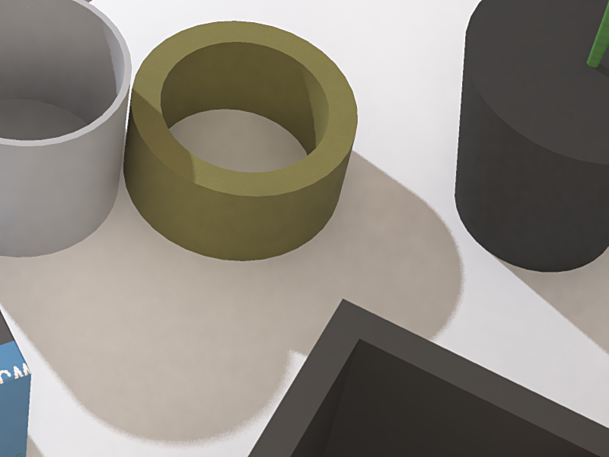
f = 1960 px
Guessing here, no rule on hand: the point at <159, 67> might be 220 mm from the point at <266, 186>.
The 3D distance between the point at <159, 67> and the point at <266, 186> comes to 79 mm.
